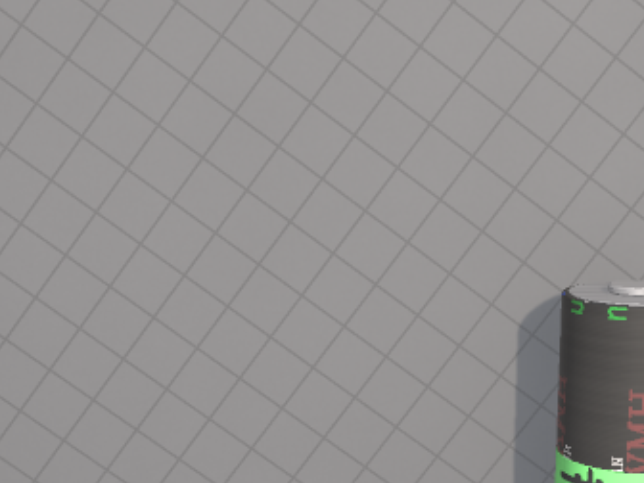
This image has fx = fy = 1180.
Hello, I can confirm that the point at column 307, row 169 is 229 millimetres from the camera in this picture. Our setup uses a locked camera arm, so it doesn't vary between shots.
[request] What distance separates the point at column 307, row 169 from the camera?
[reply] 229 millimetres.
